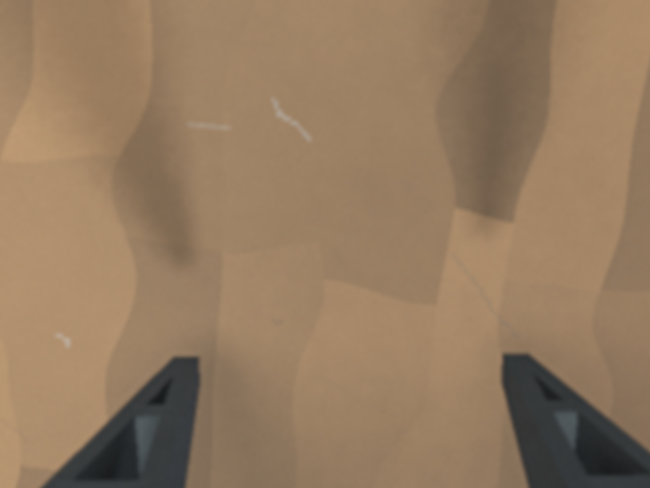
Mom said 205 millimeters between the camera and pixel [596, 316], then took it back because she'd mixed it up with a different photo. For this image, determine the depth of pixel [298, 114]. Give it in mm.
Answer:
176 millimeters
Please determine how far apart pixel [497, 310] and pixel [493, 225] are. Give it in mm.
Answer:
16 millimeters
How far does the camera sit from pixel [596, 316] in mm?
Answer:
194 millimeters
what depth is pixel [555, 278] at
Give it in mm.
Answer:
191 millimeters
